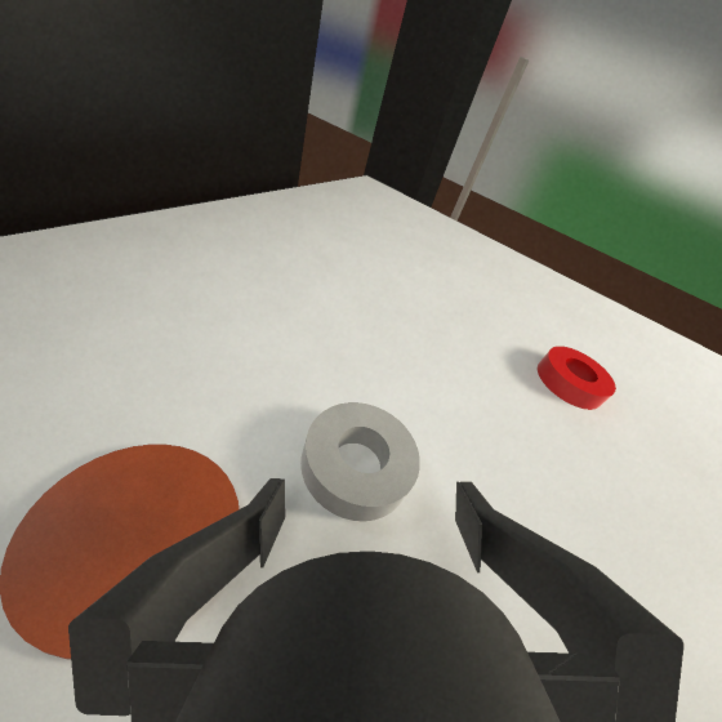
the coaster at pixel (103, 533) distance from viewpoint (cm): 16.4
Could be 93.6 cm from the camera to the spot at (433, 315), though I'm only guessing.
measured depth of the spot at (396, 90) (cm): 162.2
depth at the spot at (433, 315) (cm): 38.1
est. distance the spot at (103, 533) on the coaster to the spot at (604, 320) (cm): 56.7
